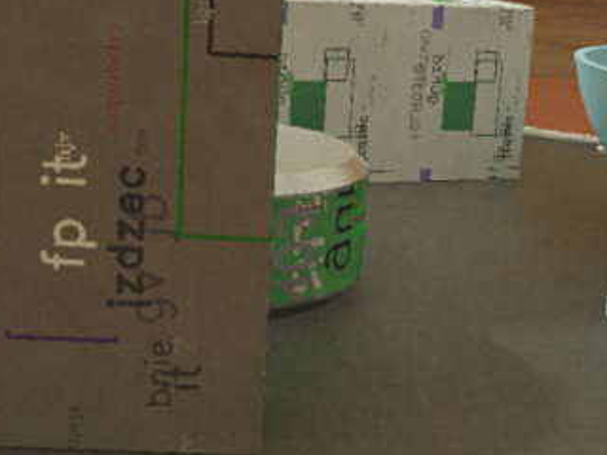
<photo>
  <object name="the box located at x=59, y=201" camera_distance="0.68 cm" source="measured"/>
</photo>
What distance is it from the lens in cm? About 21.7 cm, going by the photo. Is 0.68 cm a typo?
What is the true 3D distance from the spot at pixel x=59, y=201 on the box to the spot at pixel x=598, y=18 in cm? 71.7 cm
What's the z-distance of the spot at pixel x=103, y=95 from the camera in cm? 21.3 cm
